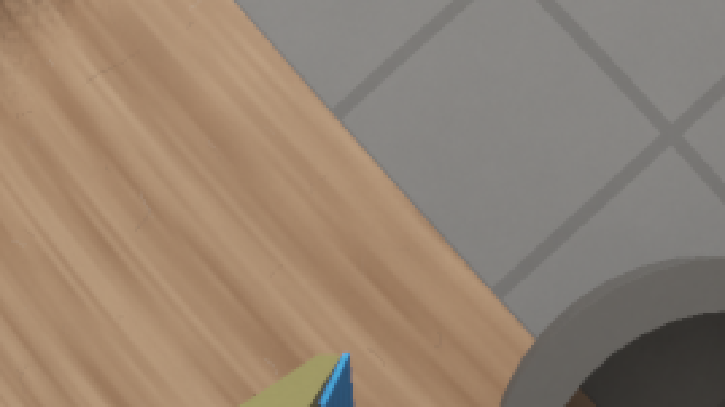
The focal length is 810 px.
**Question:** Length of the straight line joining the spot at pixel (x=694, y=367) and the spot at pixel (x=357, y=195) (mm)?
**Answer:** 84

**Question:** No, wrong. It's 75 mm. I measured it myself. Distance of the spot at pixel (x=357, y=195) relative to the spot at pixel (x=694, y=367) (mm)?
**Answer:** 75

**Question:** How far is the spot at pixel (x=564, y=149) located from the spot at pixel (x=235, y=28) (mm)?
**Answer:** 73

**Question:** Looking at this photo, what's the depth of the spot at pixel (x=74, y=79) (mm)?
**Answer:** 176

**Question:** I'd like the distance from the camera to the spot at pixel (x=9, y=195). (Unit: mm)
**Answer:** 178

